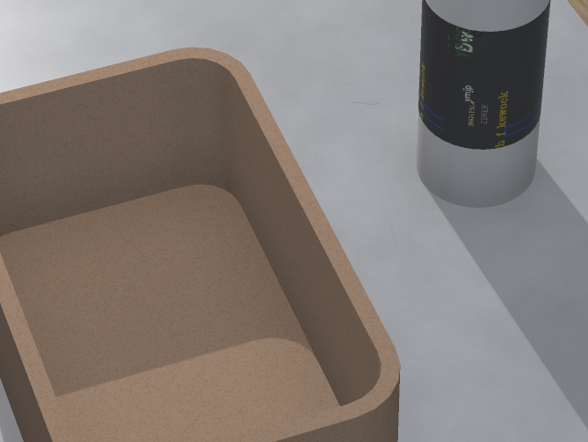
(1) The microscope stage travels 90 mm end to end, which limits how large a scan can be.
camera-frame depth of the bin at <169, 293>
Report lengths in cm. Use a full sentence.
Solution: Relative to the camera, the bin at <169, 293> sits at a depth of 110 centimeters.
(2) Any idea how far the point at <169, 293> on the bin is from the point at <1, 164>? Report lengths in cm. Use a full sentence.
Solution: The direct distance between the point at <169, 293> on the bin and the point at <1, 164> works out to 10.1 centimeters.
